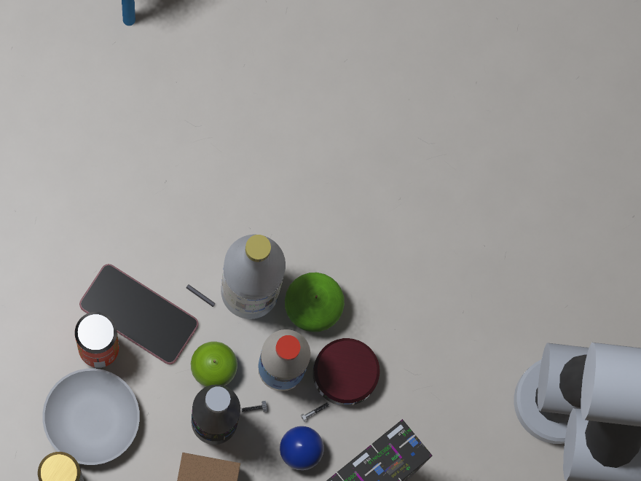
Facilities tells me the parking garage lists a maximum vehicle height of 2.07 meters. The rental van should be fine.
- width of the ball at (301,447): 0.06 meters
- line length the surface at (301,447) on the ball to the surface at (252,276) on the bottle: 0.26 meters
